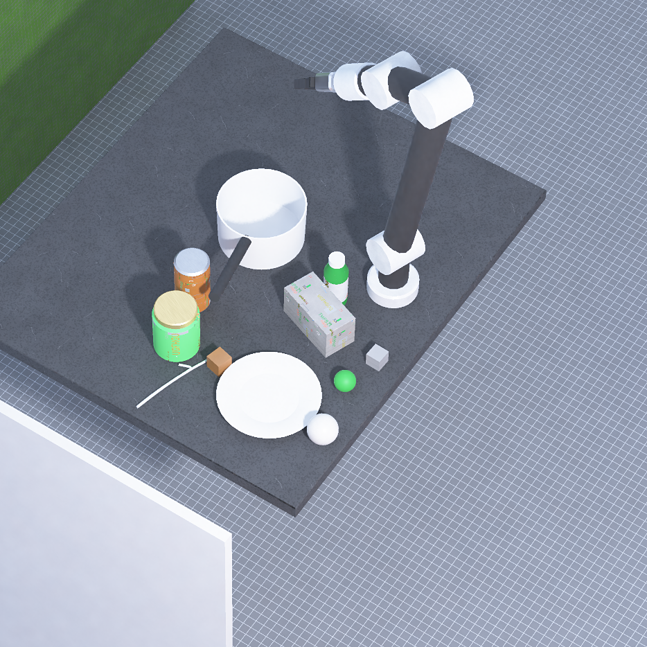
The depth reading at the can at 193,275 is 15.5 ft.
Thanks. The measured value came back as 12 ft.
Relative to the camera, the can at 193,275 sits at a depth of 12 ft.
